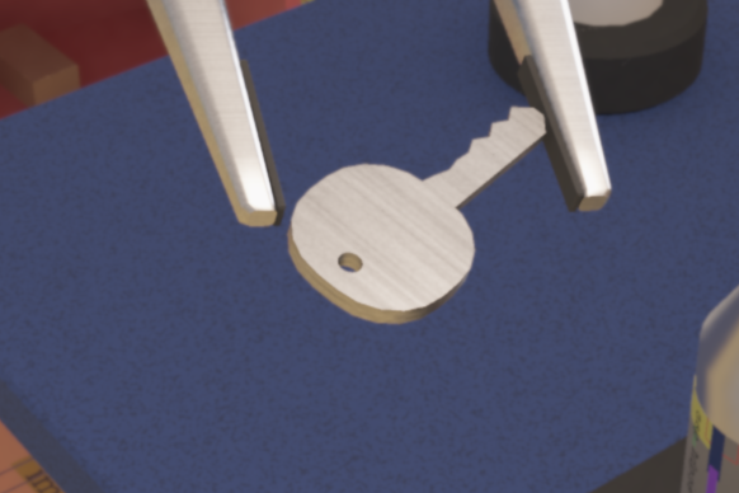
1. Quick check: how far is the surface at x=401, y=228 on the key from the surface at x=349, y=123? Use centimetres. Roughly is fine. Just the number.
53
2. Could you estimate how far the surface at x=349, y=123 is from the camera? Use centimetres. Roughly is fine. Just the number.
84
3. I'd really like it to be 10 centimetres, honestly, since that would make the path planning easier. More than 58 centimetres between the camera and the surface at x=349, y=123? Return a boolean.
True
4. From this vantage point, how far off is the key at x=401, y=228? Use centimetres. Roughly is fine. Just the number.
31
